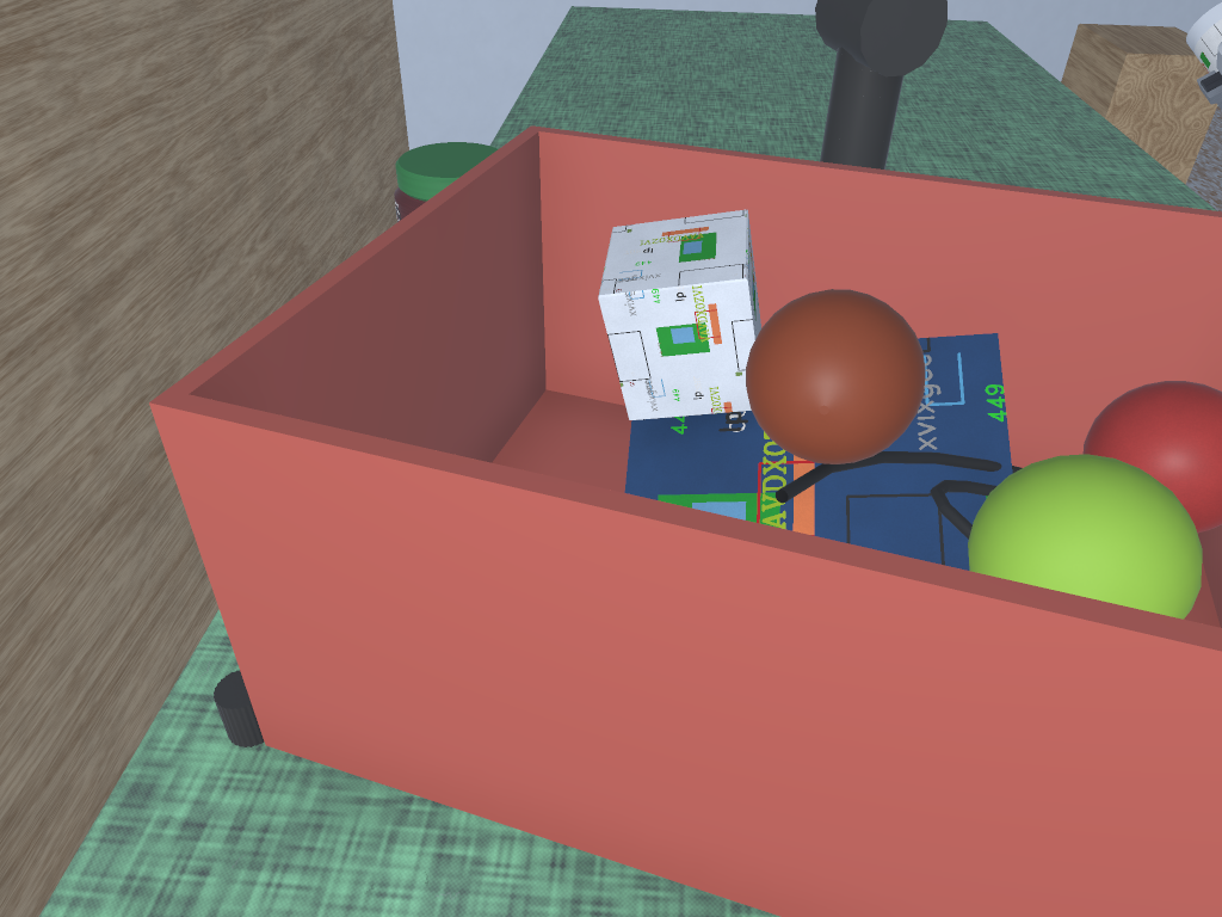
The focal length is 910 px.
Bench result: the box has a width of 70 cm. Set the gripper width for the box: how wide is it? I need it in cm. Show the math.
70 cm can't be right, so I'll go by the picture.
Distance from the camera ≈ 40.9 cm
Opposite edges: (605, 326), (758, 308)
Size in the image = √((758 - 605)² + (326 - 308)²) = 154 px
Physical size = distance from the camera × size in the image / focal length = 40.9 × 154 / 910 = 6.9 cm
